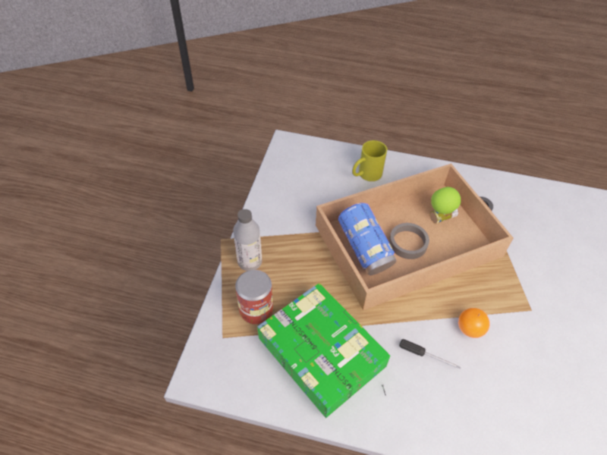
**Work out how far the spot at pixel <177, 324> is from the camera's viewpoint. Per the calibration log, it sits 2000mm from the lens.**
2000mm

